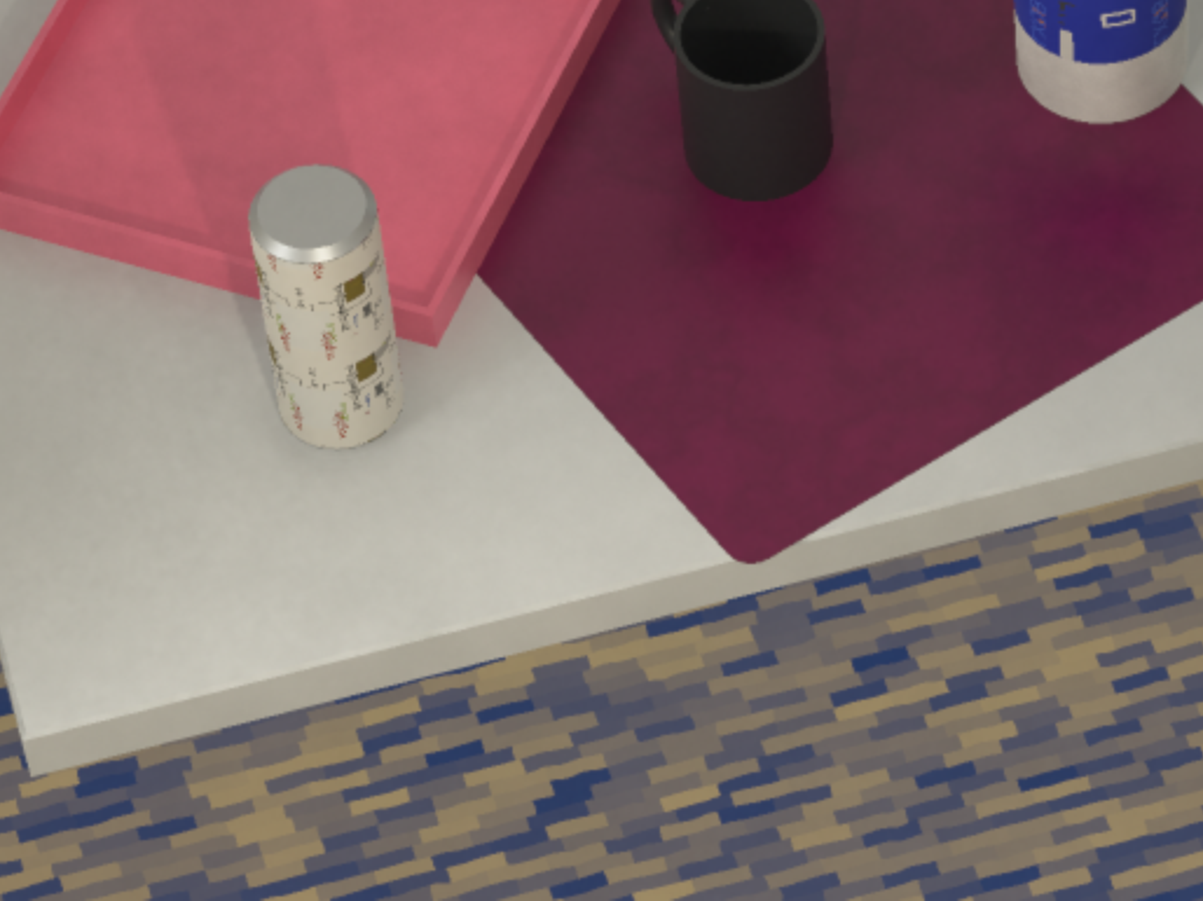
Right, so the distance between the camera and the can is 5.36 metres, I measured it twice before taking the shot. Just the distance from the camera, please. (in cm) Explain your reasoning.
Depth: about 536.0 cm (as stated)
Answer: 536.0 cm
